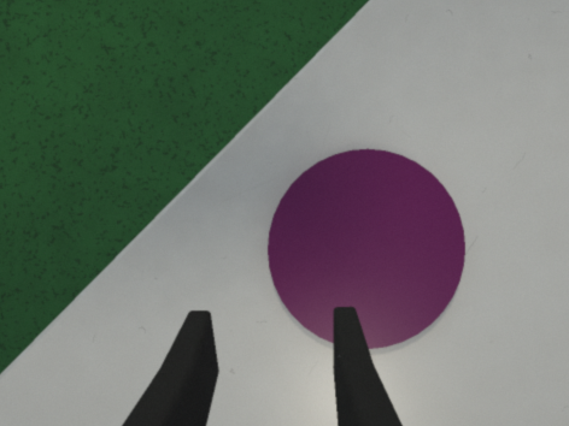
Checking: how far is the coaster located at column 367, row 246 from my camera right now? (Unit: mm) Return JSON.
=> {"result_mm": 208}
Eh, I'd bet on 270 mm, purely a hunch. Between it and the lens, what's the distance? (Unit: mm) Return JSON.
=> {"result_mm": 208}
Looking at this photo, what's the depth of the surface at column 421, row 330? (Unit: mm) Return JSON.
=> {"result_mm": 208}
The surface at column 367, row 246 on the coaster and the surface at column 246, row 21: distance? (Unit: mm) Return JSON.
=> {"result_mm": 893}
